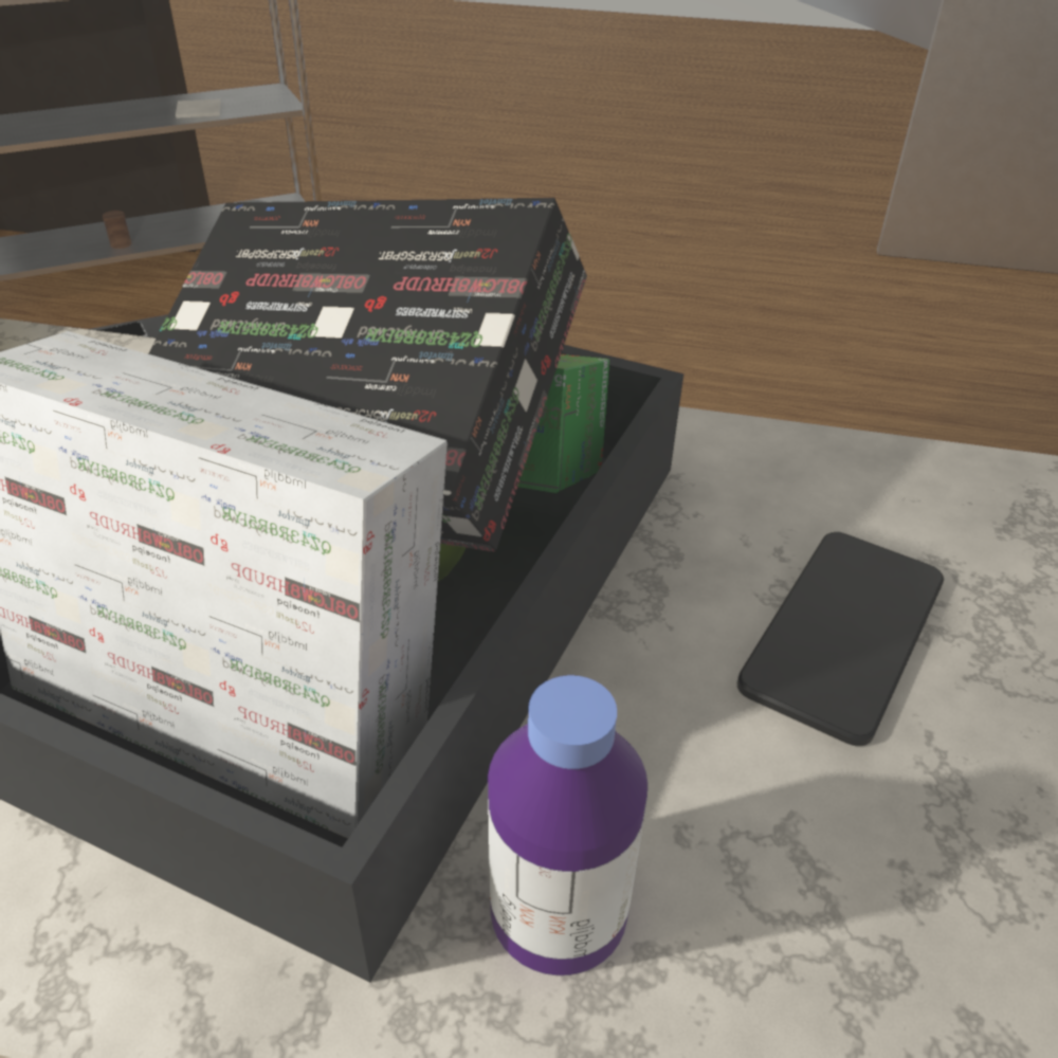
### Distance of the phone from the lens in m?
Around 0.533 m.

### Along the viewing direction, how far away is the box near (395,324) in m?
Around 0.478 m.

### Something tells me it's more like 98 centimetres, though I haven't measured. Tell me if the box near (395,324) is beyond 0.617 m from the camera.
Nope.

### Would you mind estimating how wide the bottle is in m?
Around 0.055 m.

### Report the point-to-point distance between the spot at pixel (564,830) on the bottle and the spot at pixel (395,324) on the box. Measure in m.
Around 0.258 m.

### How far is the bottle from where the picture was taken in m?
Around 0.338 m.

